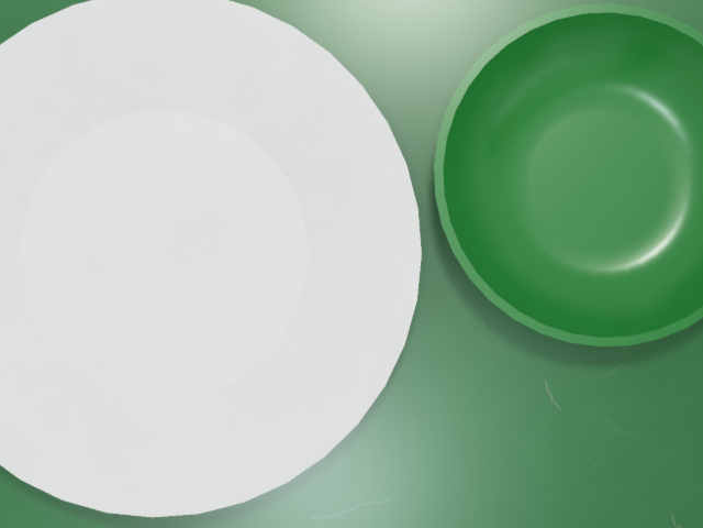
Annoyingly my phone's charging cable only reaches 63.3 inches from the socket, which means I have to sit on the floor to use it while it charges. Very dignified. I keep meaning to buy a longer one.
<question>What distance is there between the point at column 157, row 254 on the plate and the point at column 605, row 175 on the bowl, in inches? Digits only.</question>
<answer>6</answer>
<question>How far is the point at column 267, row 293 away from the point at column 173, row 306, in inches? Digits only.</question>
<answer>1.3</answer>
